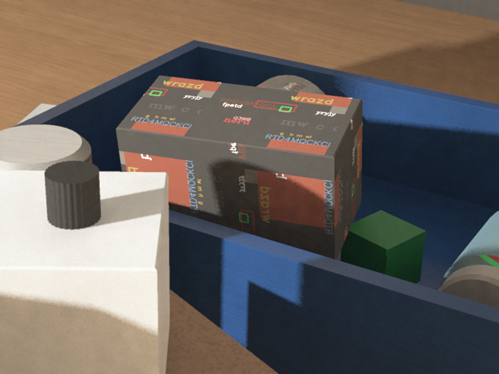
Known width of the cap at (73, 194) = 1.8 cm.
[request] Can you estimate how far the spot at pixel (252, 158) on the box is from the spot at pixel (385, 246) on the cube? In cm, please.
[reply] 9.3 cm
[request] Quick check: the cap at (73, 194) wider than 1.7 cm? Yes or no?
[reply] yes
